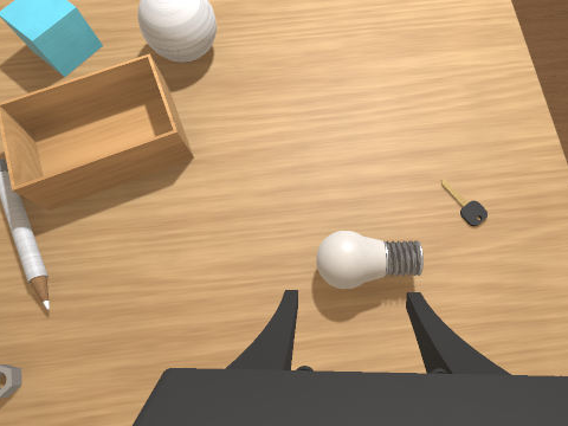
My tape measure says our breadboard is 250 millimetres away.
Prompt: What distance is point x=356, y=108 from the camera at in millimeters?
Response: 355 millimetres

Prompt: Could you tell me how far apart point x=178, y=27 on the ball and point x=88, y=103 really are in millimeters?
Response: 101 millimetres

